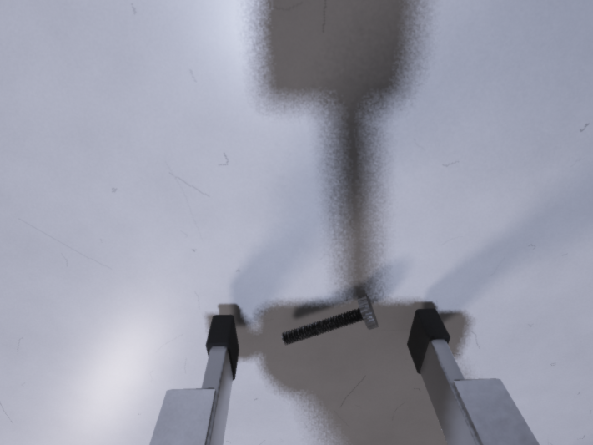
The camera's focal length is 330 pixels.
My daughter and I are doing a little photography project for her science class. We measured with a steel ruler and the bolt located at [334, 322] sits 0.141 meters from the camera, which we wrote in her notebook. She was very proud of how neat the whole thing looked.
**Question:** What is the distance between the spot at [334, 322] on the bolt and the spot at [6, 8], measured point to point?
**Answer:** approx. 0.151 meters

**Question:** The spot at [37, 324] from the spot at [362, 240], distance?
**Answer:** approx. 0.156 meters

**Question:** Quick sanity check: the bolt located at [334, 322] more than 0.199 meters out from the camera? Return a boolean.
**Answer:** false

